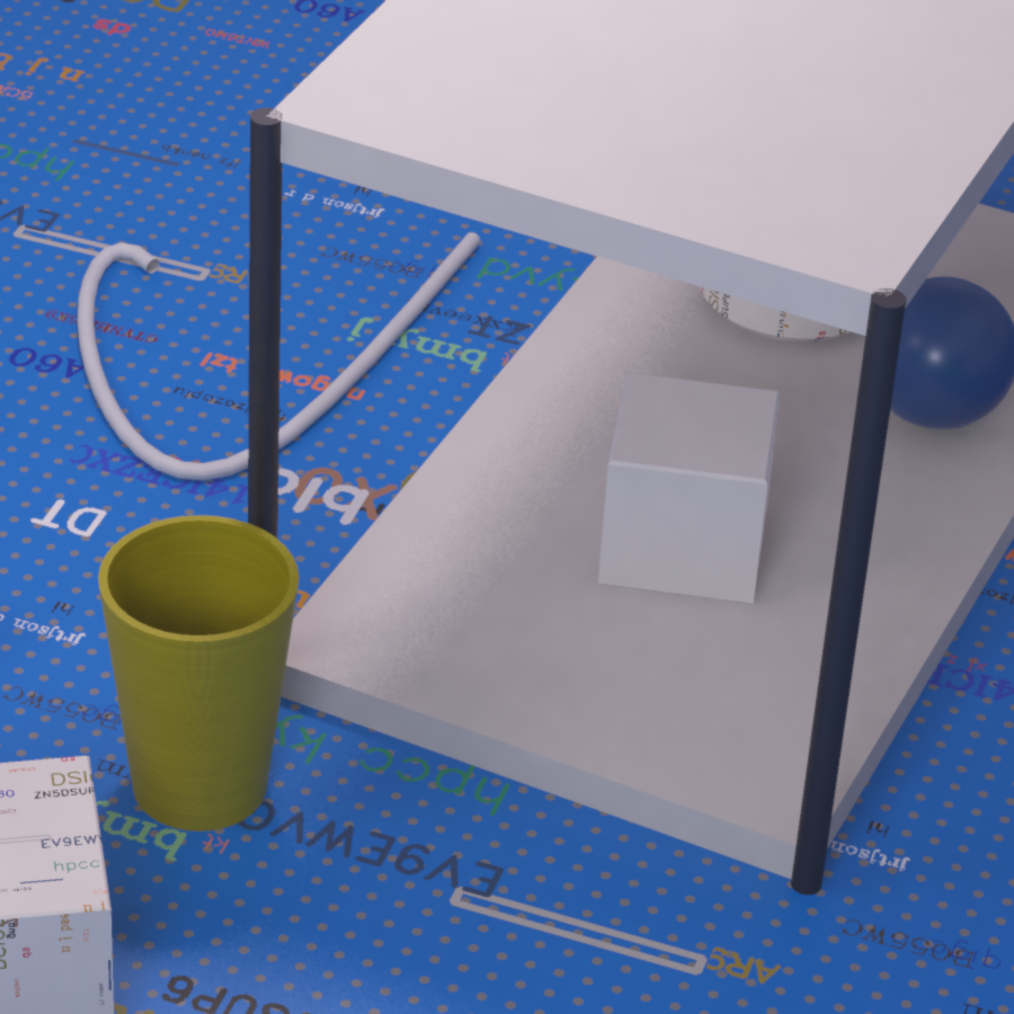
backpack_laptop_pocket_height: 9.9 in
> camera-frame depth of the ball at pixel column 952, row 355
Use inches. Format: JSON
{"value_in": 52.6}
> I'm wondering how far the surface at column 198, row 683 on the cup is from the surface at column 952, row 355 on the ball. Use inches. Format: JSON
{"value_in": 13.8}
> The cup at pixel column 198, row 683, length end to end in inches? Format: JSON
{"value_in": 4.2}
